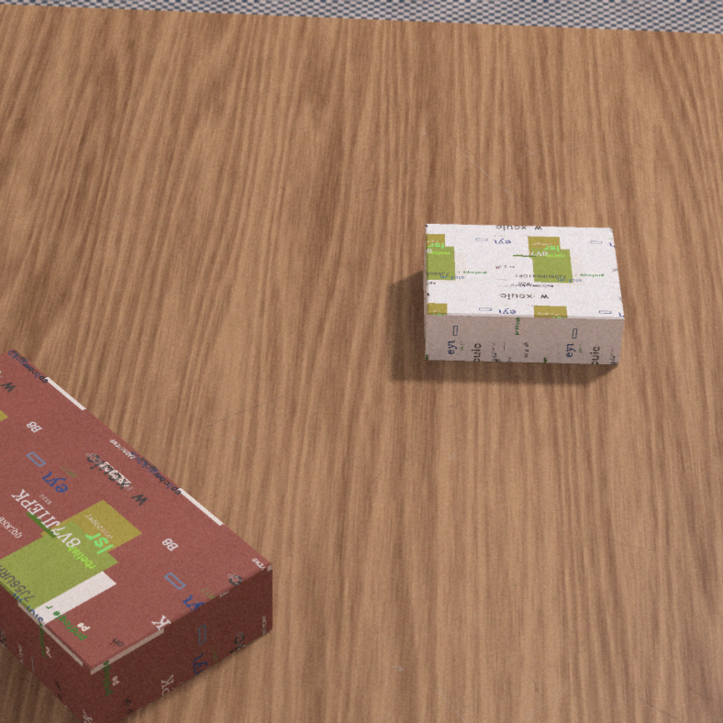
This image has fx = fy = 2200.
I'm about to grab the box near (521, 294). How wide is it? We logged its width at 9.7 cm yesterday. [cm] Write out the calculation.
Physical size = 9.7 cm (given)
Answer: 9.7 cm
